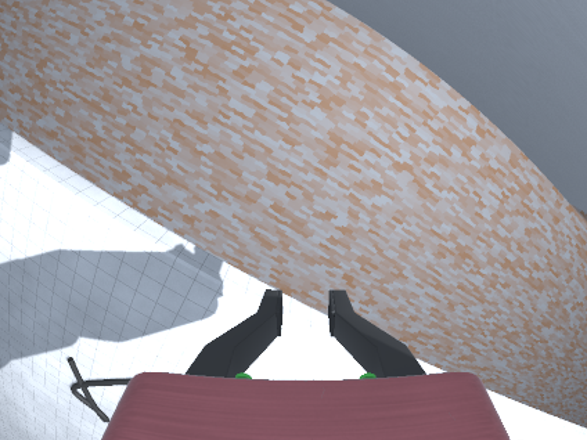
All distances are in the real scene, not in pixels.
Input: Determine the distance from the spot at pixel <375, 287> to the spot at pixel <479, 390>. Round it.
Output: 88 cm.
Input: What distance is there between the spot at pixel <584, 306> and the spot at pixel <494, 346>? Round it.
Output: 42 cm.
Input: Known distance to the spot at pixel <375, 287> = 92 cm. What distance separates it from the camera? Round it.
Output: 92 cm.
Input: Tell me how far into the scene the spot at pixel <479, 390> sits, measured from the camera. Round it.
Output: 7 cm.
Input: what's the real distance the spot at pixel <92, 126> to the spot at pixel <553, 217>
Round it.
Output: 133 cm.
